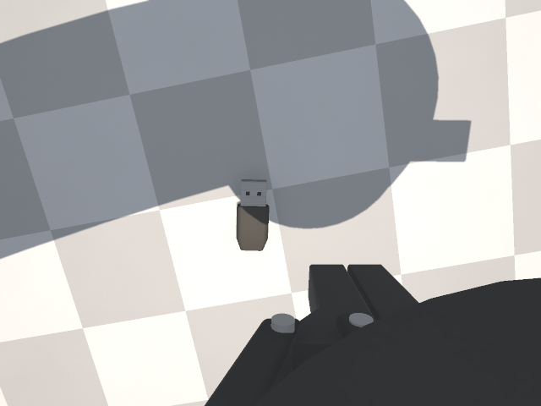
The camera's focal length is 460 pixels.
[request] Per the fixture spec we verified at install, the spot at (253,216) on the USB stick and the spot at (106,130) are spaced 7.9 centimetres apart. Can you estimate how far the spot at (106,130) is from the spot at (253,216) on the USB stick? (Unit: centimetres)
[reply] 7.9 centimetres
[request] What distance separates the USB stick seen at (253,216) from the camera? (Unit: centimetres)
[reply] 21.4 centimetres
